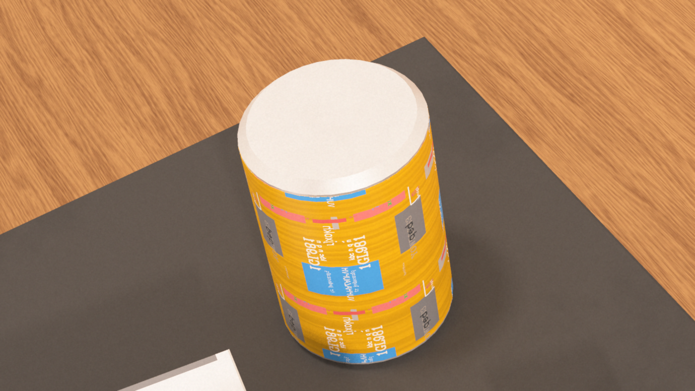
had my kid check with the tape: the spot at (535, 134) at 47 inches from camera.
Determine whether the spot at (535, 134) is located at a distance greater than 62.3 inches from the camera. No.
